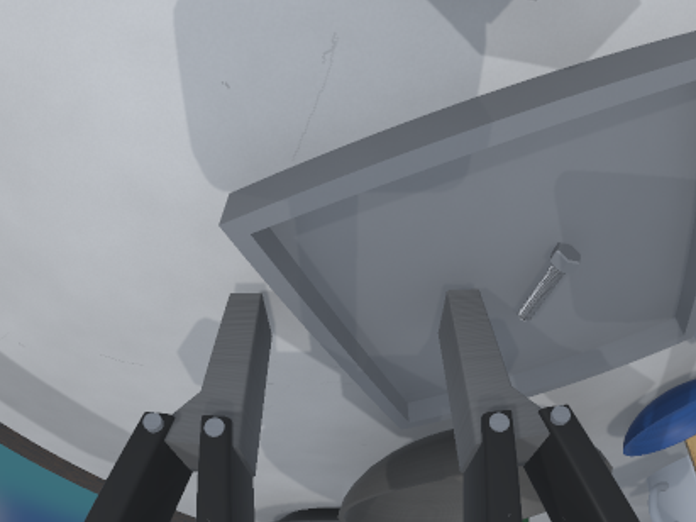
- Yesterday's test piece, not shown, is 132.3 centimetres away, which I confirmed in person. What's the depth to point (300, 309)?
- 12 centimetres
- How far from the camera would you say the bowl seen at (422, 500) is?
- 25.5 centimetres
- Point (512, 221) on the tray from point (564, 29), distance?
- 5 centimetres
